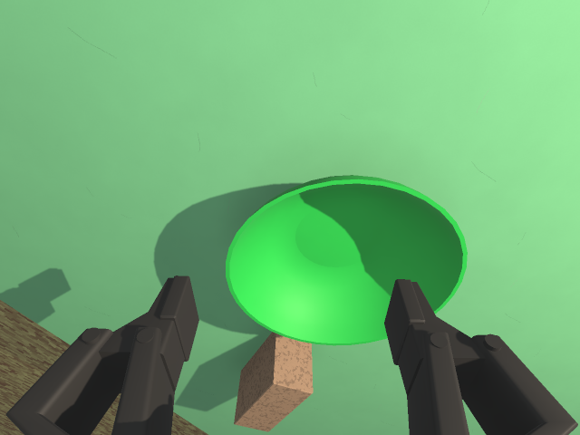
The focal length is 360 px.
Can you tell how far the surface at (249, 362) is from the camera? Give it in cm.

43

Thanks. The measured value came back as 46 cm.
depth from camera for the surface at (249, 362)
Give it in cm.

46

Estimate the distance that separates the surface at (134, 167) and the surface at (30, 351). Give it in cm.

256.8

